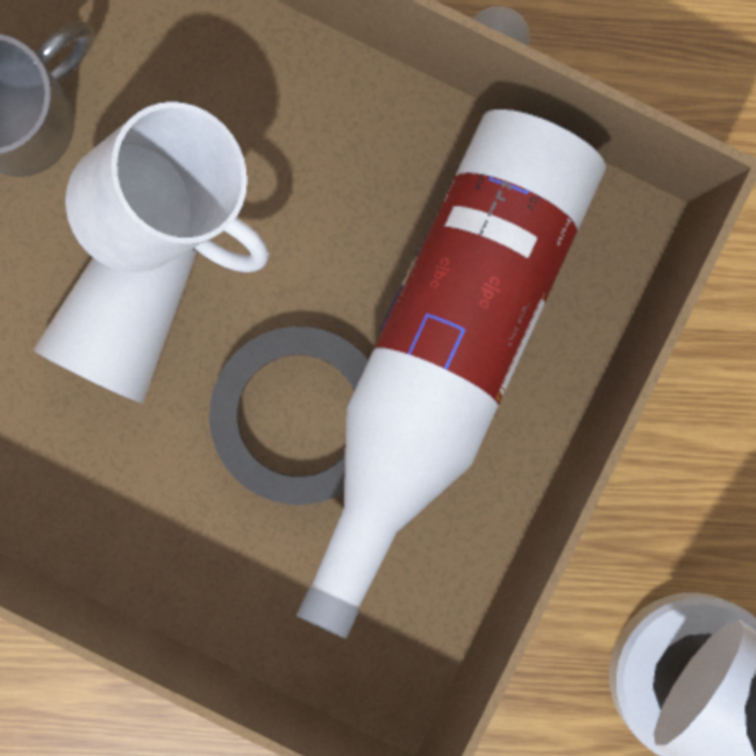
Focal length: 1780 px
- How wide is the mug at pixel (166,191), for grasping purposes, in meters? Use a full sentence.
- Edge to edge, the mug at pixel (166,191) spans 0.106 meters.
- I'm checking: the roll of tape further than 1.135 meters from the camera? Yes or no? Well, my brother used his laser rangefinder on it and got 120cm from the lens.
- Yes.
